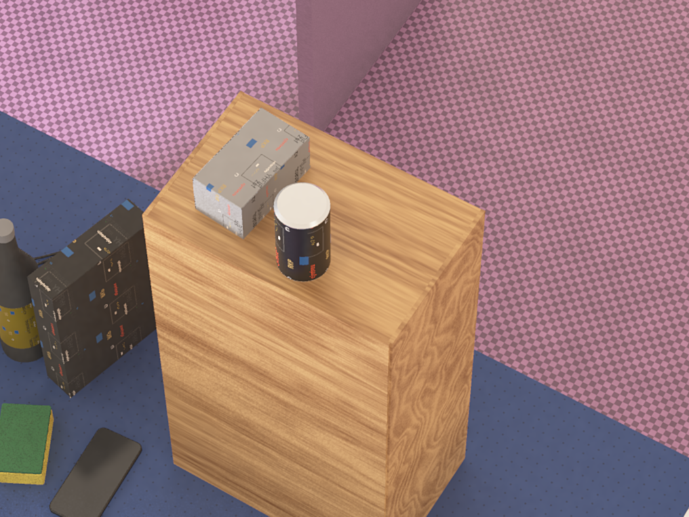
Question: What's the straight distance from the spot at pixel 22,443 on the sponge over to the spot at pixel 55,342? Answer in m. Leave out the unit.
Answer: 0.16

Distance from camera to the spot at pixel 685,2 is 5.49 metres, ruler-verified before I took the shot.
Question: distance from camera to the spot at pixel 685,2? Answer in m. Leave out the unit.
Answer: 5.49

